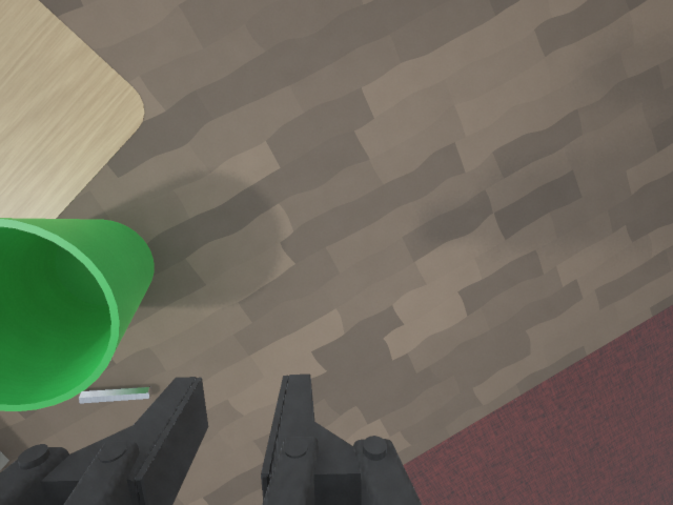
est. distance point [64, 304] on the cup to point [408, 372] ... 9.2 inches
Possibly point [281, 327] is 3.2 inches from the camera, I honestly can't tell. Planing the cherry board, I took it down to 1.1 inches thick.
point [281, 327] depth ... 9.9 inches
